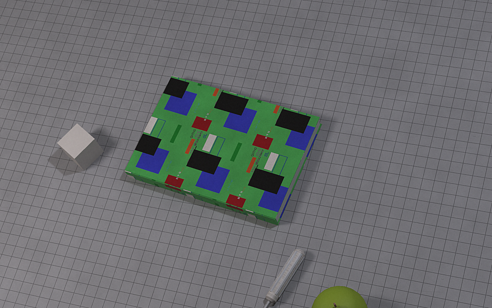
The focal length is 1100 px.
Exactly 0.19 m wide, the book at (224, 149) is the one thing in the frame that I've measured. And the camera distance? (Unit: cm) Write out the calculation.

True span = 19.0 cm (given)
Endpoints: (205, 202), (240, 94)
Apparent span = sqrt((240 - 205)**2 + (202 - 94)**2) = 114 px
Depth = focal length * true span / apparent span = 1100 * 19.0 / 114 = 183.3 cm
